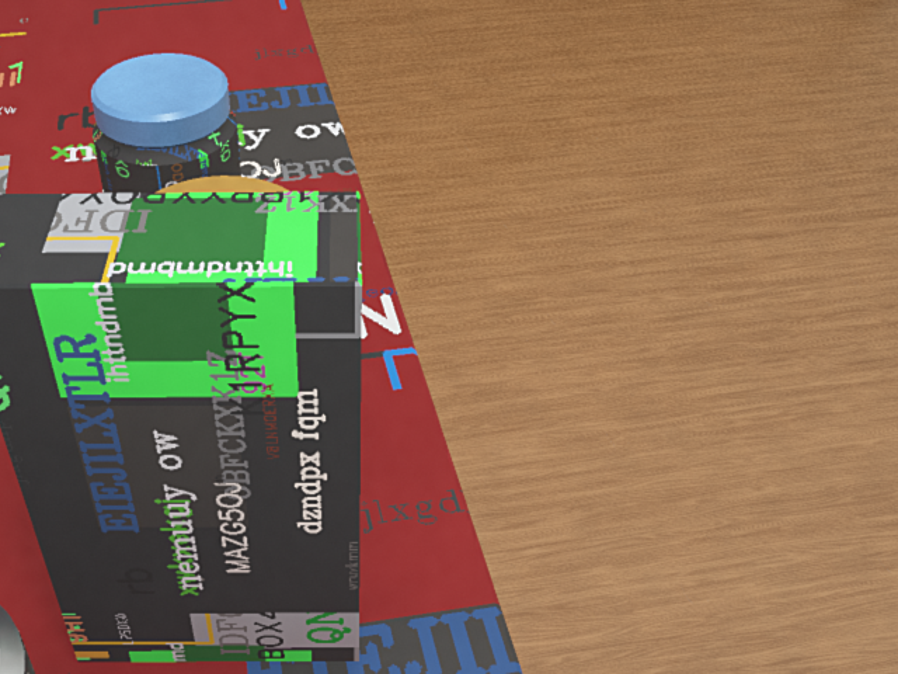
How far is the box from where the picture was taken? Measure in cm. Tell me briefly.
Somewhere near 27 centimetres.

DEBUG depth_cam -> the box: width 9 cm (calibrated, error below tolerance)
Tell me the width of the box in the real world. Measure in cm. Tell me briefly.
9 centimetres

